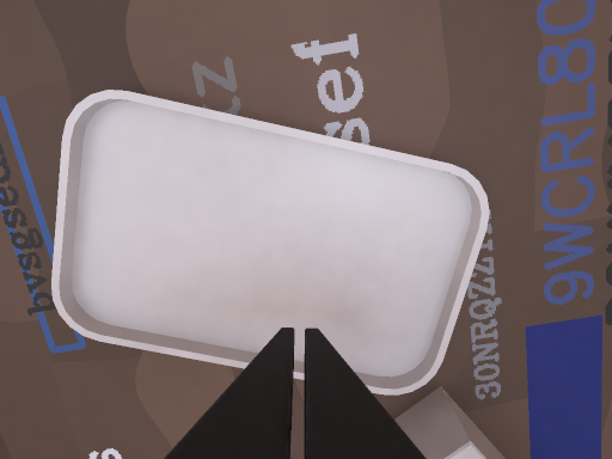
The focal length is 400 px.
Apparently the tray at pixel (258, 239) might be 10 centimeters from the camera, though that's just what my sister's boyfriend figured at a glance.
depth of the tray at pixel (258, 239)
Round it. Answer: 17 centimeters
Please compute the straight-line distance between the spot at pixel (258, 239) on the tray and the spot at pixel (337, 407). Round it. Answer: 9 centimeters
